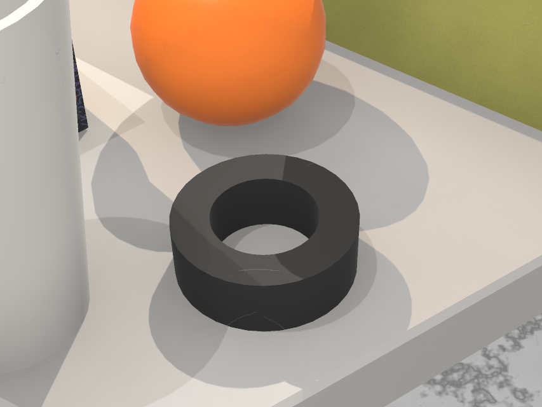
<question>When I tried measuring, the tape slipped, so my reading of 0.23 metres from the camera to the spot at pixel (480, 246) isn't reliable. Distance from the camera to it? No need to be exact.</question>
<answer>Around 0.3 metres</answer>
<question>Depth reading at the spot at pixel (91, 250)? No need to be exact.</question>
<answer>Around 0.3 metres</answer>
